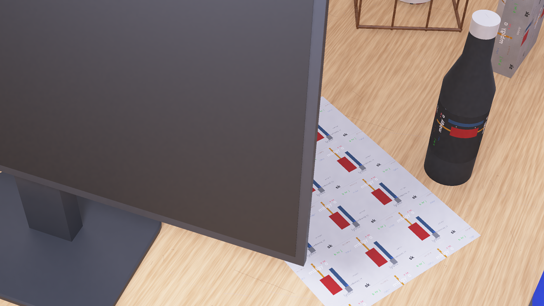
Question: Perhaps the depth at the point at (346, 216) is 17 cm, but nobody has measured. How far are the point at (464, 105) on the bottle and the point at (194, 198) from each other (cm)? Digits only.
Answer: 33.8

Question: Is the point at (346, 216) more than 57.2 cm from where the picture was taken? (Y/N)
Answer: Y

